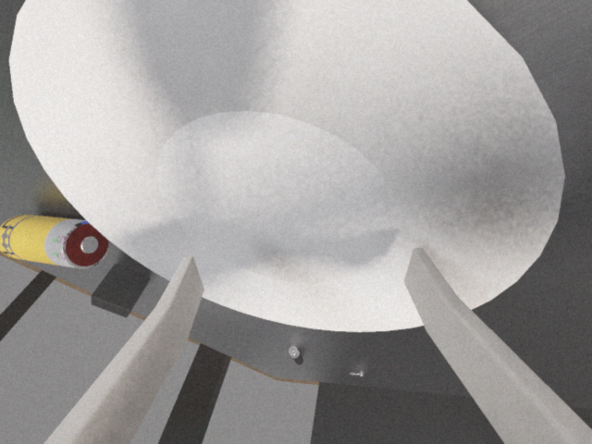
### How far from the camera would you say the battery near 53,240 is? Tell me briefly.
Around 0.171 m.

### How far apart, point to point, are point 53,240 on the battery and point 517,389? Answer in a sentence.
My estimate is 0.236 m.

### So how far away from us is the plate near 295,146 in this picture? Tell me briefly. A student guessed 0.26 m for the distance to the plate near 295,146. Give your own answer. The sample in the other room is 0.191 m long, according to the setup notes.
0.101 m.

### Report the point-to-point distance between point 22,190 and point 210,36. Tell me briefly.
Straight line: 0.197 m.

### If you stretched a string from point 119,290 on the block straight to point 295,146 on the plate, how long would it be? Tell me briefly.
Estimated: 0.226 m.

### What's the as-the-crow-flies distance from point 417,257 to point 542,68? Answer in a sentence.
It's about 0.067 m.

